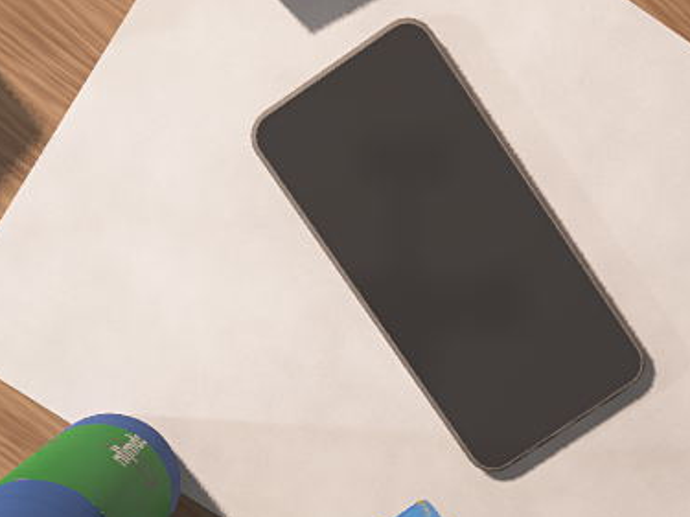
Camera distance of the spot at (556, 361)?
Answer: Around 35 centimetres.
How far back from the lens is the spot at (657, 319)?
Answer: That's 35 centimetres.
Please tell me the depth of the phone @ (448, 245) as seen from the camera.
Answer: The phone @ (448, 245) sits about 34 centimetres away.
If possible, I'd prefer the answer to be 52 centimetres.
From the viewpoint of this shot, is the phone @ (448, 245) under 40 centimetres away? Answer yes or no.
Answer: Yes.
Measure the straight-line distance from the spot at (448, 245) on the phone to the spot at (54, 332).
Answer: Roughly 14 centimetres.
